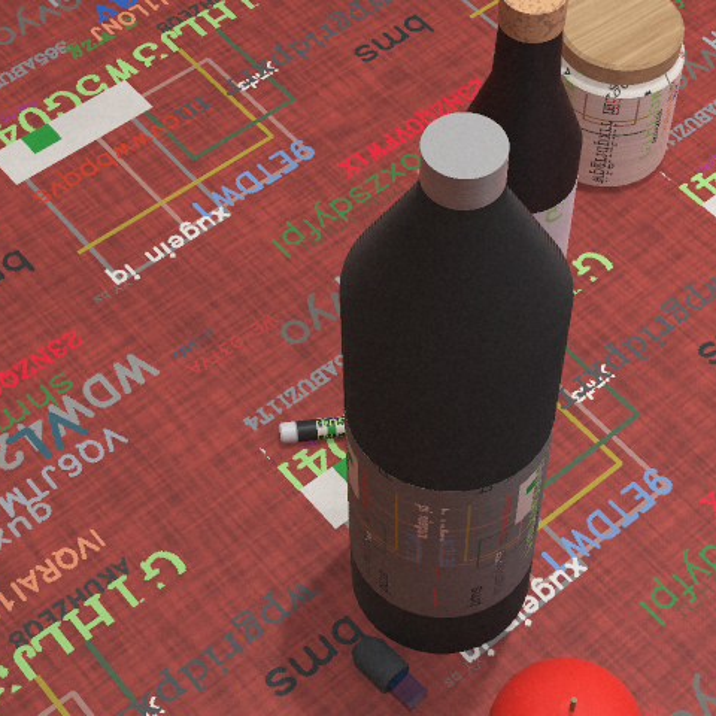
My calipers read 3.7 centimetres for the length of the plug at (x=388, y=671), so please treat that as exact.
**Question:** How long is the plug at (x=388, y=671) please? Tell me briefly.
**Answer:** 3.7 centimetres.

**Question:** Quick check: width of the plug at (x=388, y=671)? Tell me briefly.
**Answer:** 1.6 centimetres

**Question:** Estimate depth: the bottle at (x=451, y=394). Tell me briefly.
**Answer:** The camera is 53.1 centimetres from the bottle at (x=451, y=394).

